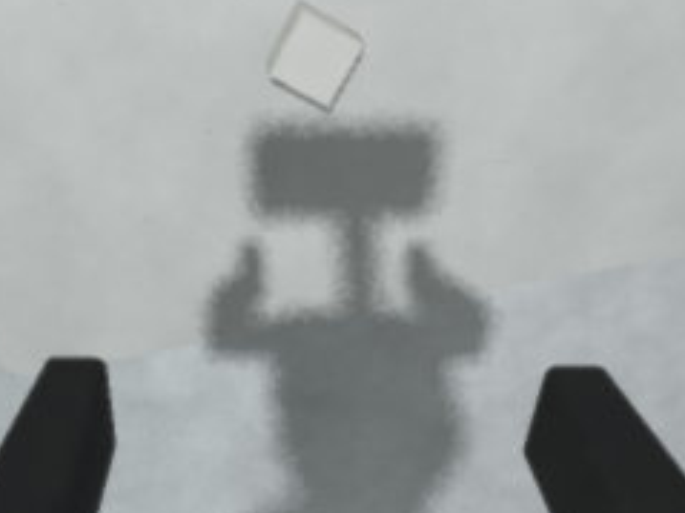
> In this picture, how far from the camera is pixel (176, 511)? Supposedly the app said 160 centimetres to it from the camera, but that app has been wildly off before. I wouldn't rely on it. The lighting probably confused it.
51.4 centimetres
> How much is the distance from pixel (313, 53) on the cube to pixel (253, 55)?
4.4 centimetres
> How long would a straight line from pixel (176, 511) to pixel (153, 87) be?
30.2 centimetres
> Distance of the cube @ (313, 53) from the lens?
35.6 centimetres
